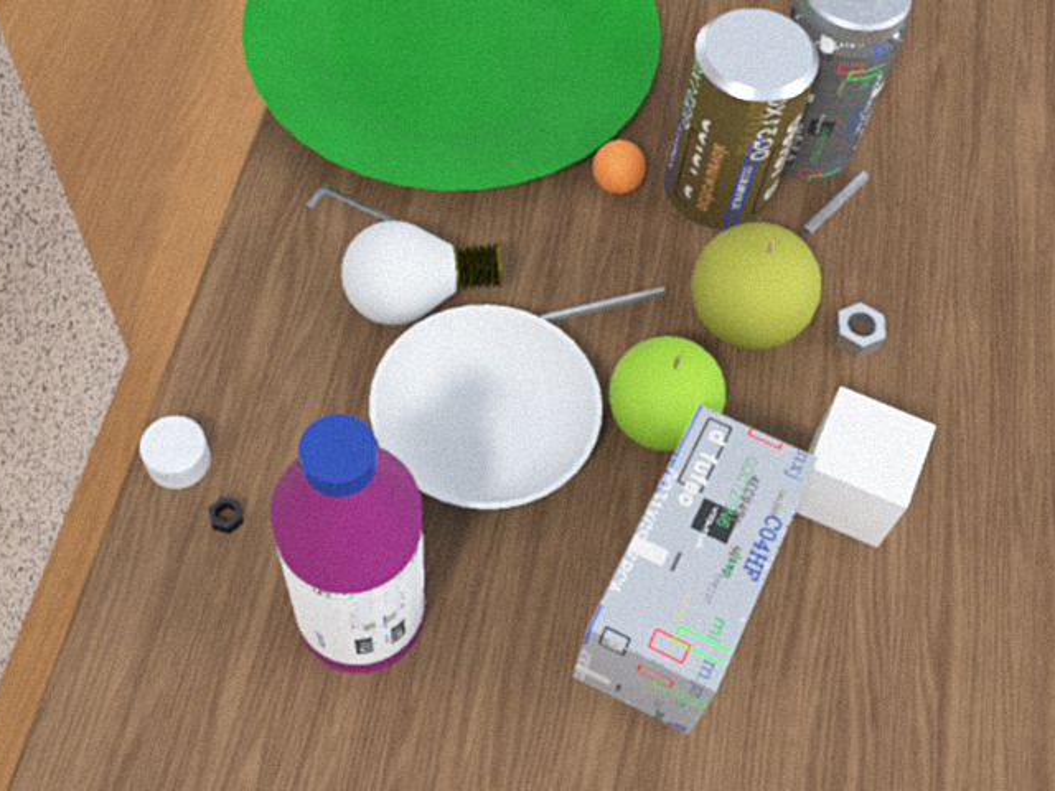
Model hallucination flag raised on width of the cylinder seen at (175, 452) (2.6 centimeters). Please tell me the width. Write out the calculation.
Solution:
Depth: about 69.0 cm
Edges: (143, 462), (204, 442)
Size in pixels = sqrt((204 - 143)^2 + (462 - 442)^2) = 64 px
Focal length: about 1330 px
True size = depth * size in pixels / focal length = 69.0 * 64 / 1330 = 3.3 cm
